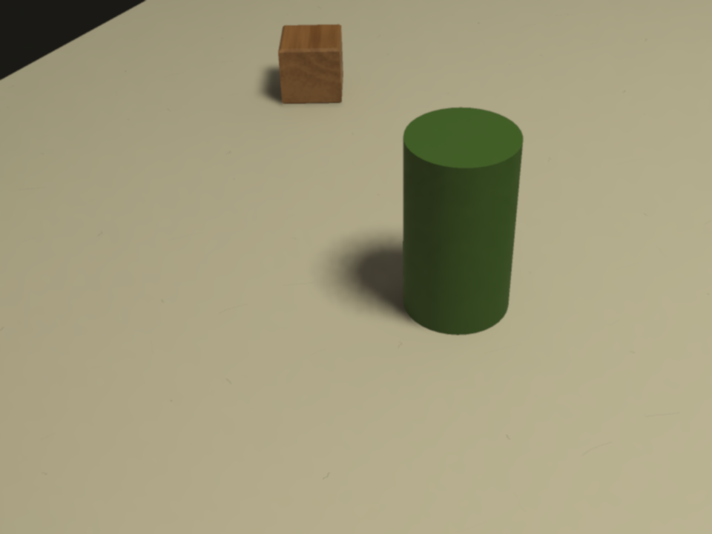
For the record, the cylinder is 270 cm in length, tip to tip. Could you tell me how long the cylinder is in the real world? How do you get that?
270 cm can't be right, so I'll go by the picture.
Depth ≈ 40.4 cm
Opposite edges: (459, 334), (463, 108)
Apparent size = √((463 - 459)² + (334 - 108)²) = 226 px
Focal length ≈ 980 px
Real size = depth × apparent size / focal length = 40.4 × 226 / 980 = 9.3 cm
